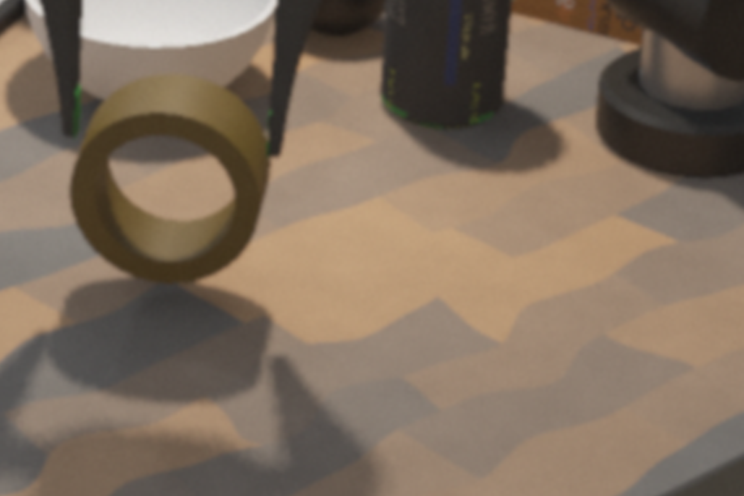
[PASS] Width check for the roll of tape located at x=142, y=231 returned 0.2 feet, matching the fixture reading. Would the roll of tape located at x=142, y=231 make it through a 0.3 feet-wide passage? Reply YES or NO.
YES.

